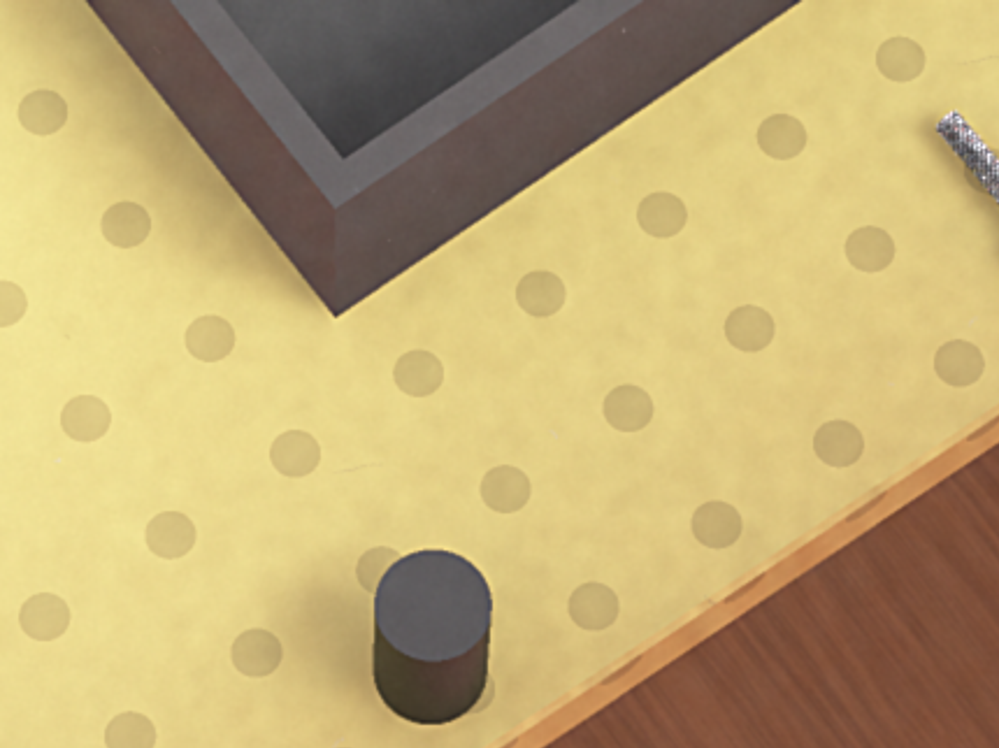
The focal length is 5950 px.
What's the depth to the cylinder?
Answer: Approximately 148 centimeters.
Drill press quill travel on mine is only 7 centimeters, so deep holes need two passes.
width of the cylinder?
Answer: Approximately 3 centimeters.
